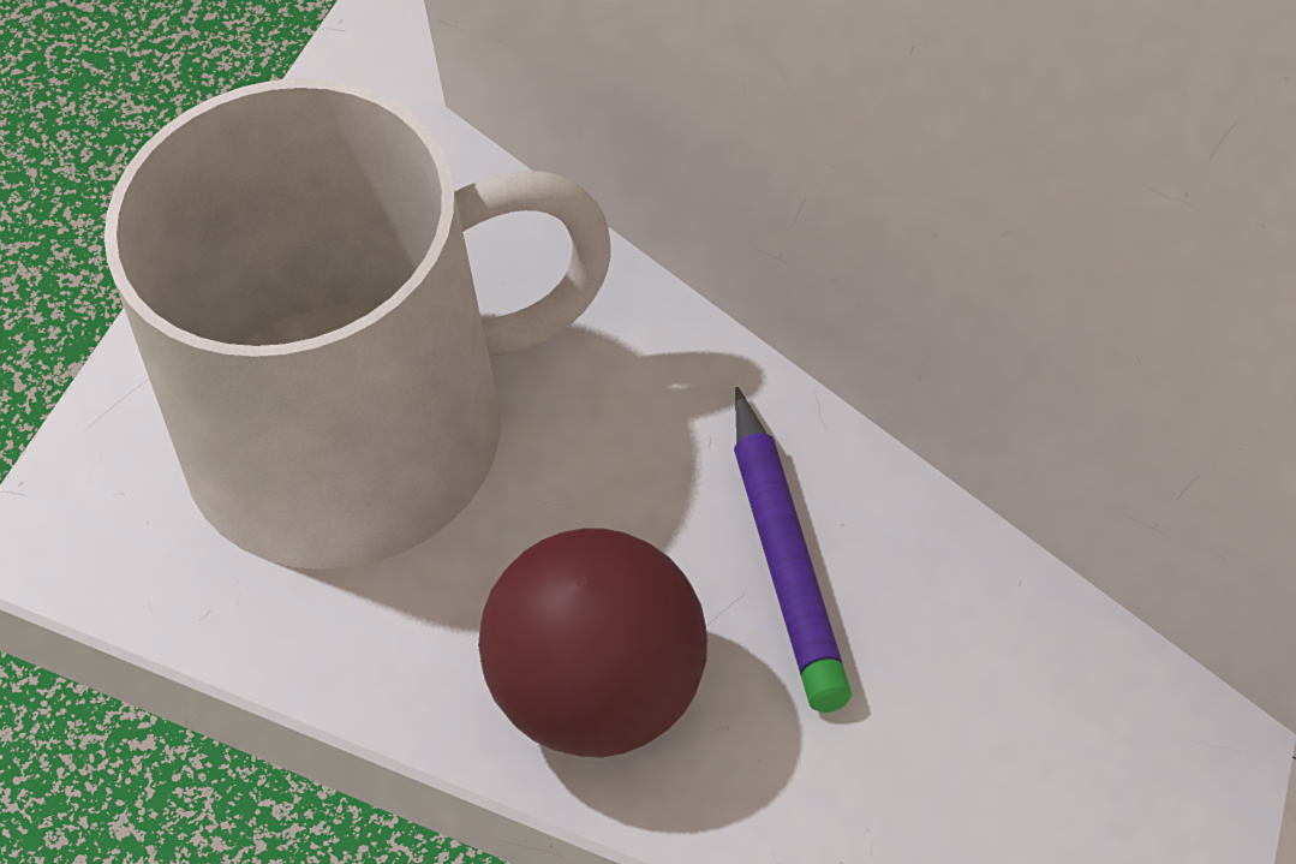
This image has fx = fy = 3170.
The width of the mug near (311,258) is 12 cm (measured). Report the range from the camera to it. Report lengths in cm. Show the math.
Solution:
Real size = 12.0 cm, as given
Edge pixels: (115, 188), (500, 421)
Size in the image = √((500 - 115)² + (421 - 188)²) = 450 px
Depth = focal length · real size / size in the image = 3170 · 12.0 / 450 = 84.5 cm
